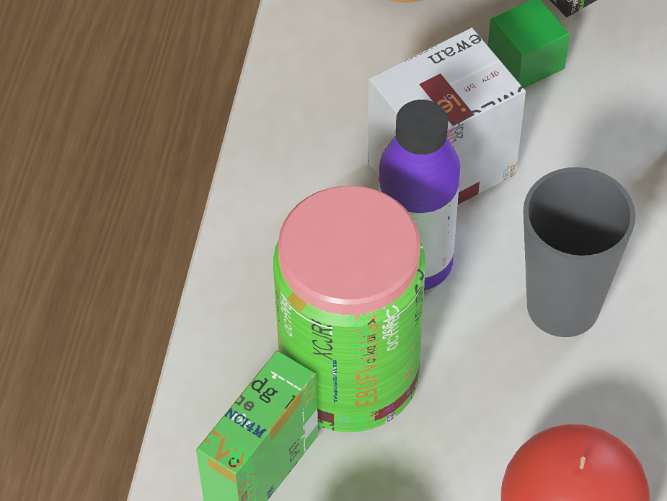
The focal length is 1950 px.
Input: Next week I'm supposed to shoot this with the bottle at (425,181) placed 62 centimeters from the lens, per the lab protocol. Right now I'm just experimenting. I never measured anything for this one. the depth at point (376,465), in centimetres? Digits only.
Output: 116.2
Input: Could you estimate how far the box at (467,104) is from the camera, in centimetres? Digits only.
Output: 119.6
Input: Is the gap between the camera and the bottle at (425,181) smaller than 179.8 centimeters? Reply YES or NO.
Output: YES
